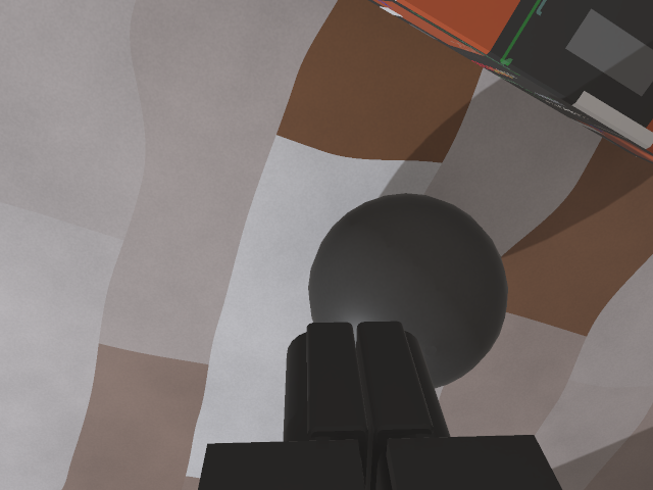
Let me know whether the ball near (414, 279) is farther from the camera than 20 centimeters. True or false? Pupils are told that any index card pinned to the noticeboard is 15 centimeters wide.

False

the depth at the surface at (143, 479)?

21.7 centimeters

